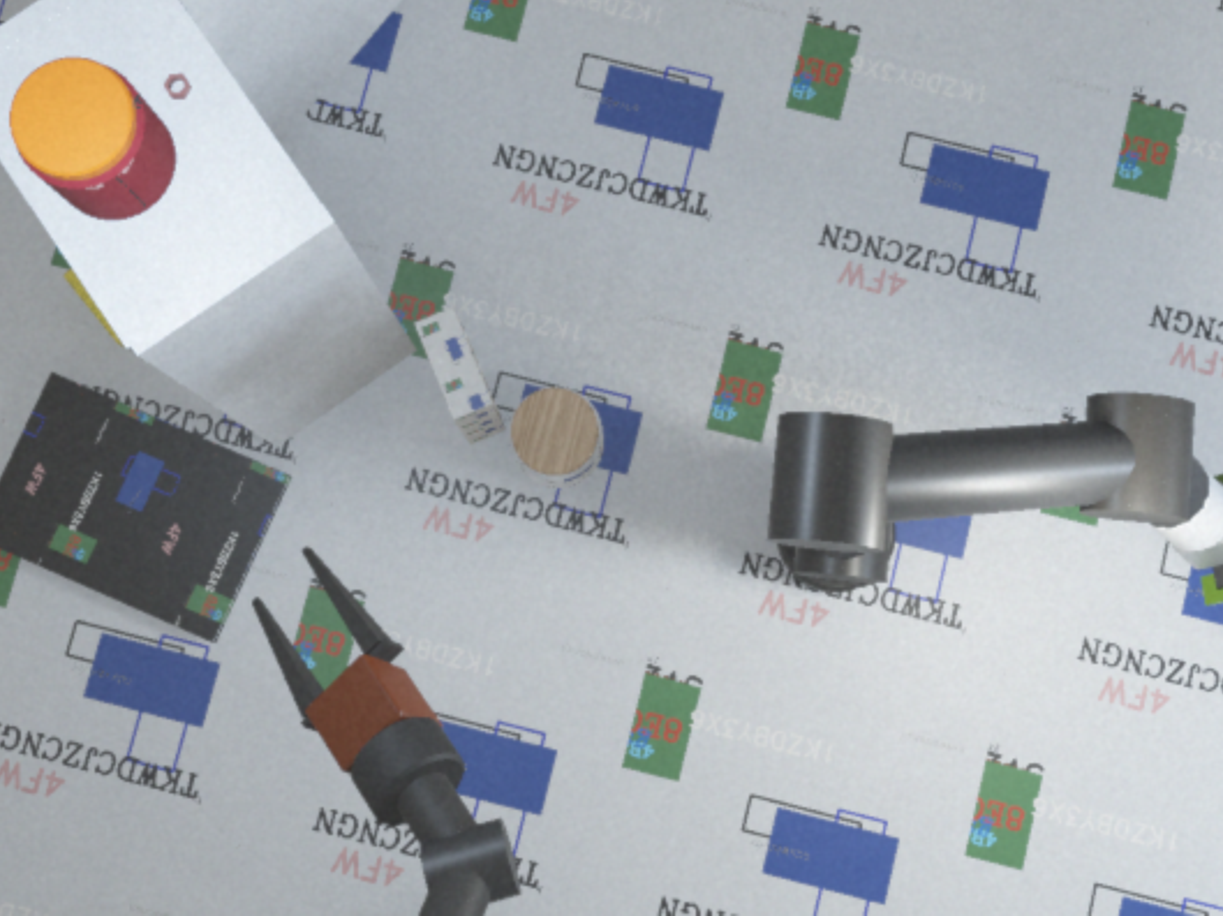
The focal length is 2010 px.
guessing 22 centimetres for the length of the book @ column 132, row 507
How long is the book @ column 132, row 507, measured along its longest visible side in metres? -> 0.25
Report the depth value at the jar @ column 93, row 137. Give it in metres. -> 1.27
